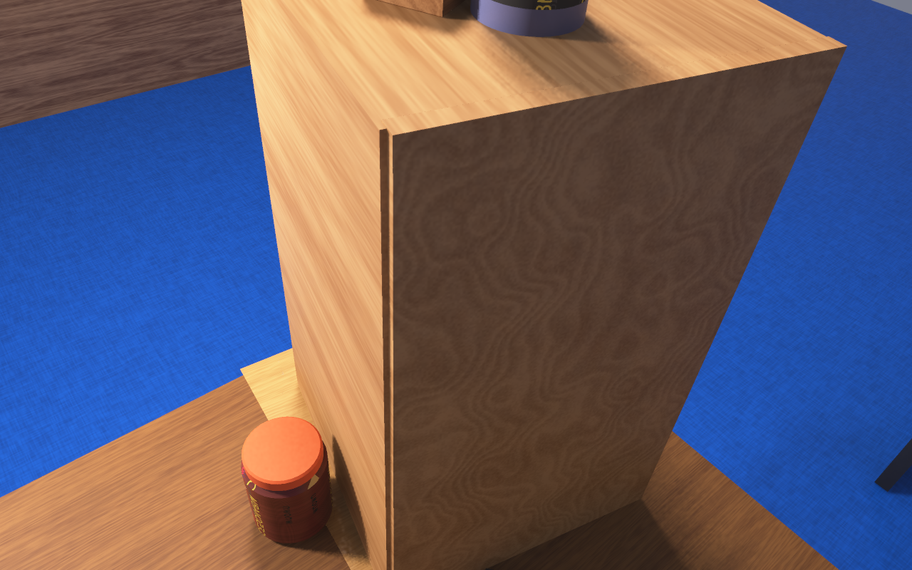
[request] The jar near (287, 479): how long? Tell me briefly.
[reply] Around 12.3 cm, longest side.
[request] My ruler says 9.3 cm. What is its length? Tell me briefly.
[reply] 9.3 cm.
